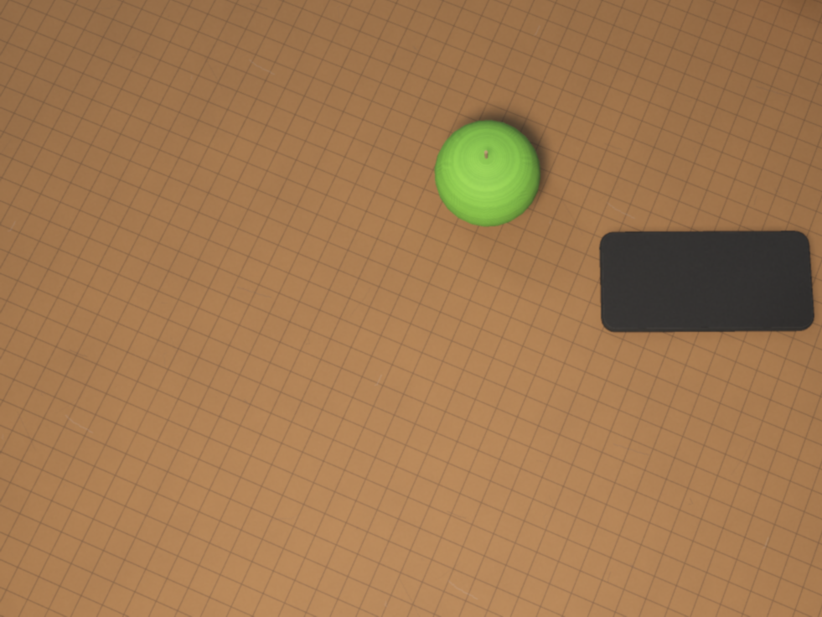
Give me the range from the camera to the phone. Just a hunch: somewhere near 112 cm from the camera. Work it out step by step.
True size ~ 7.6 cm
Endpoints: (706, 232), (707, 331)
Size in pixels = sqrt((707 - 706)**2 + (331 - 232)**2) = 99 px
Focal length ~ 1170 px
Depth = focal length * true size / size in pixels = 1170 * 7.6 / 99 = 89.8 cm
